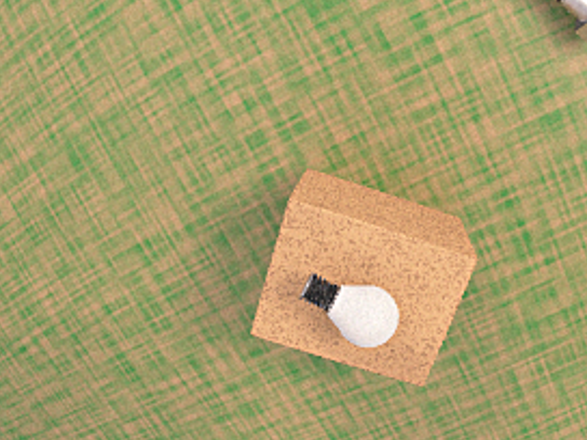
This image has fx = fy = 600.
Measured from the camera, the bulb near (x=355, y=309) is 0.24 meters away.
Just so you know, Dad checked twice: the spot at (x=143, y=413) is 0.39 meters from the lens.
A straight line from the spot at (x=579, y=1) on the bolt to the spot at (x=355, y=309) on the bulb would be 0.19 meters long.
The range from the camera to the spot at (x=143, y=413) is 0.39 meters.
